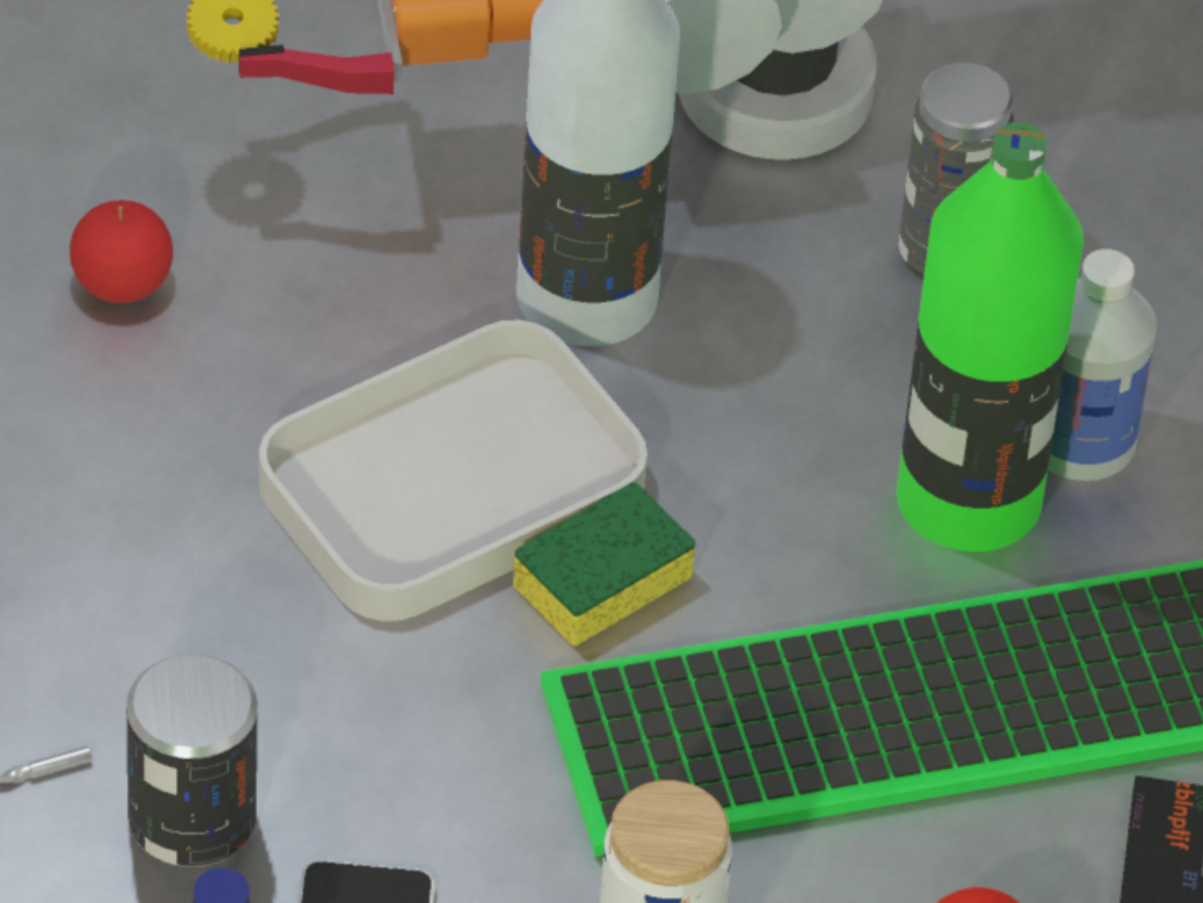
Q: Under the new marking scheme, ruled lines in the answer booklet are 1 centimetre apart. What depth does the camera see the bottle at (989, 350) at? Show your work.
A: Actual size ≈ 8.6 cm
Opposite edges: (918, 326), (1065, 347)
Apparent size = √((1065 − 918)² + (347 − 326)²) = 148 px
Focal length ≈ 6230 px
Distance = focal length × actual size / apparent size = 6230 × 8.6 / 148 = 362.0 cm
